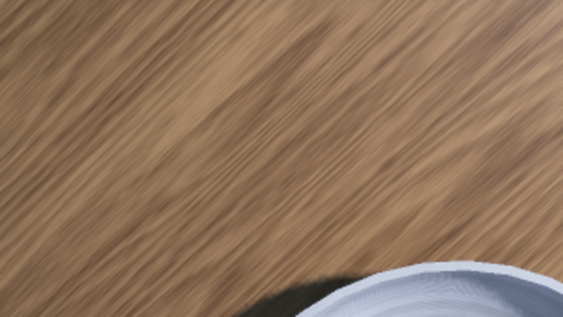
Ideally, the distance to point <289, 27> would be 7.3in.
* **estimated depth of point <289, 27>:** 8.8in
